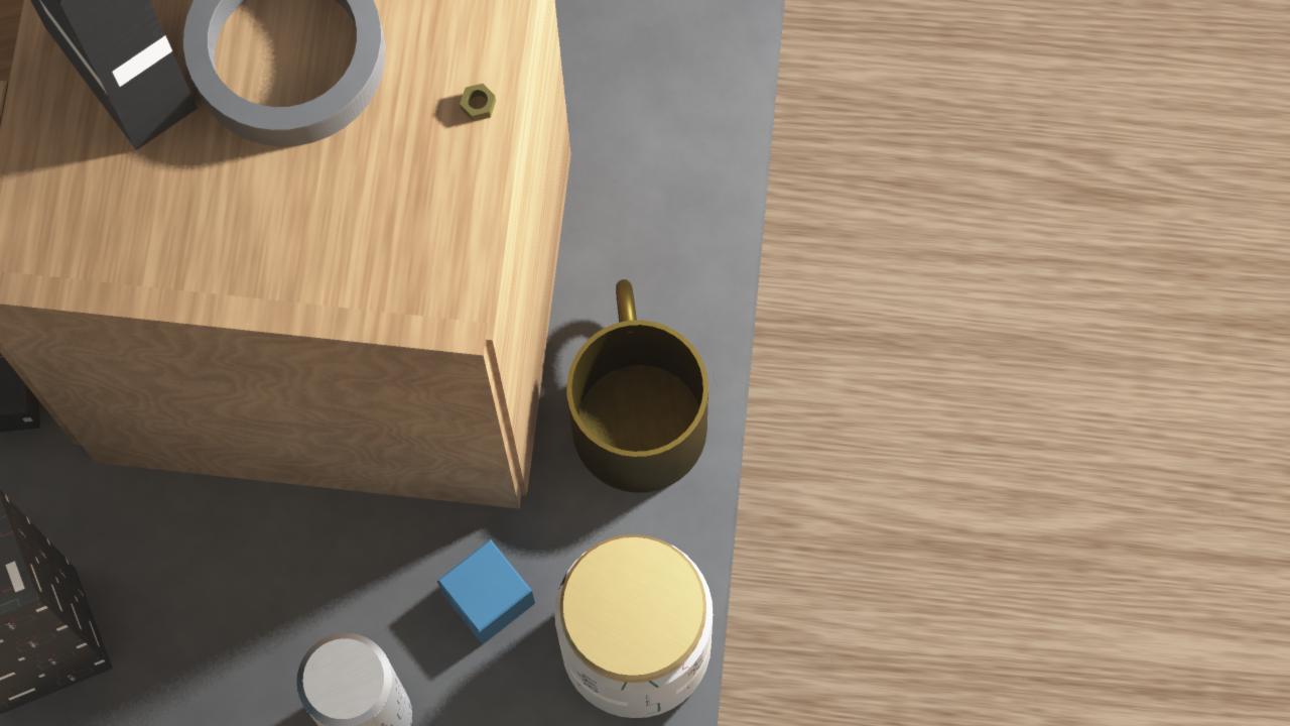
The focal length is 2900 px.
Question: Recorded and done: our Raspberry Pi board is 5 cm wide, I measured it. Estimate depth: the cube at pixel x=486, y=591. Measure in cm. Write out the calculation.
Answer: Actual size: about 4.2 cm
Edge pixels: (459, 613), (514, 569)
Size in the image = sqrt((514 - 459)^2 + (613 - 569)^2) = 70 px
Distance from the camera = focal length * actual size / size in the image = 2900 * 4.2 / 70 = 174.0 cm
